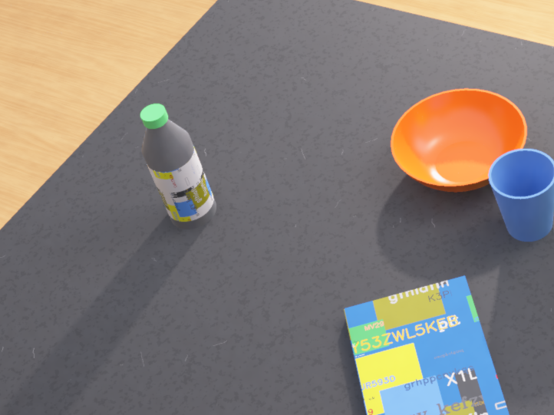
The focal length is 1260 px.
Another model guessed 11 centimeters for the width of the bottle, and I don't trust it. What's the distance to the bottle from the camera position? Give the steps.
Real size ≈ 5.9 cm
Edges: (152, 175), (197, 156)
Apparent size = √((197 − 152)² + (175 − 156)²) = 49 px
Distance from the camera = focal length × real size / apparent size = 1260 × 5.9 / 49 = 151.7 cm
